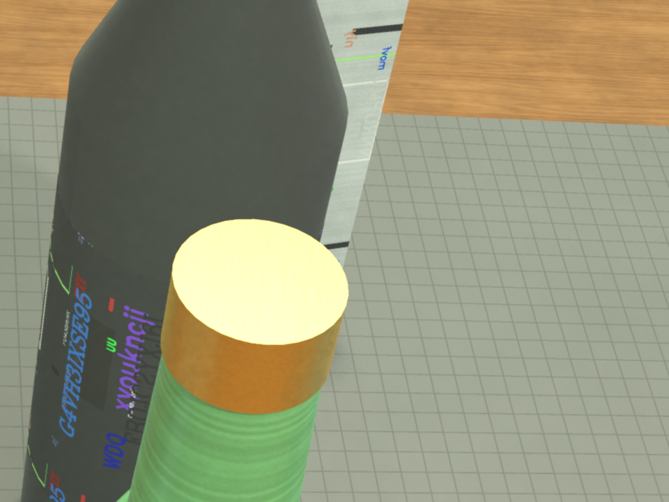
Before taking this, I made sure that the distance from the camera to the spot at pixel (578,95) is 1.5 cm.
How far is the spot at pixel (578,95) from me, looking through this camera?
1.5 cm can't be right. It looks like about 216.4 cm.

